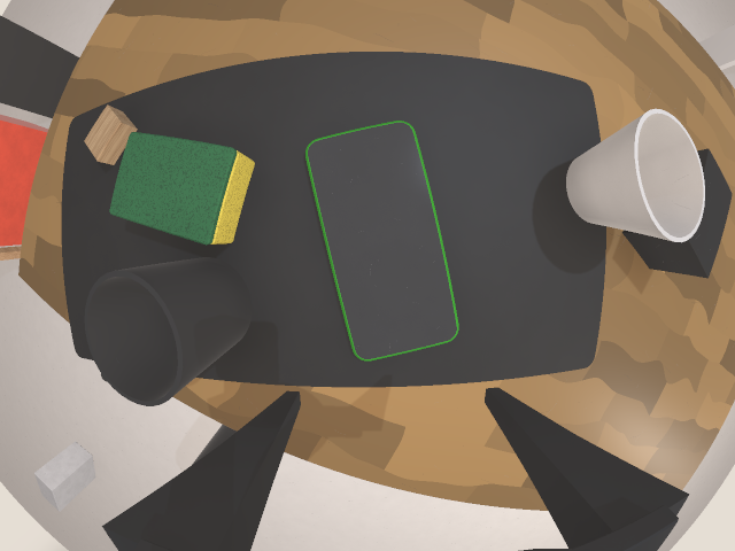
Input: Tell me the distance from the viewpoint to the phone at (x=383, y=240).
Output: 210 millimeters
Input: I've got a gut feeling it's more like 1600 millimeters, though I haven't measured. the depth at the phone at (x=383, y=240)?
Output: 210 millimeters
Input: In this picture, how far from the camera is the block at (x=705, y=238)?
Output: 142 millimeters
